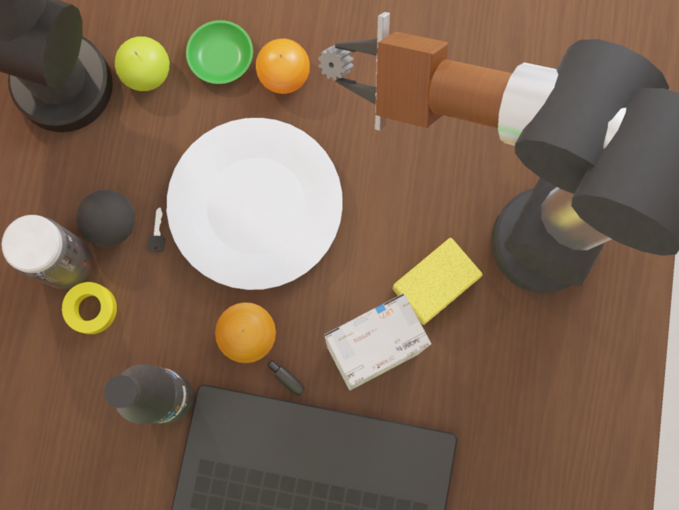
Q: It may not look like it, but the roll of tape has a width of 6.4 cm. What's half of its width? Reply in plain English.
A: That comes to 3.2 cm.
